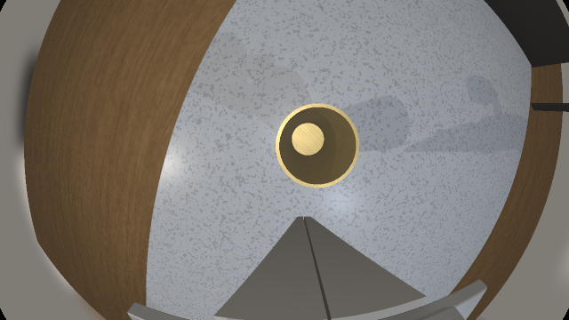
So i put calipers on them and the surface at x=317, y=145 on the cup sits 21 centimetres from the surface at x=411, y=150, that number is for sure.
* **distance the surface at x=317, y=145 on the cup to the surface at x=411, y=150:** 21 centimetres.
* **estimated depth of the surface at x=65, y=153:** 174.9 centimetres.
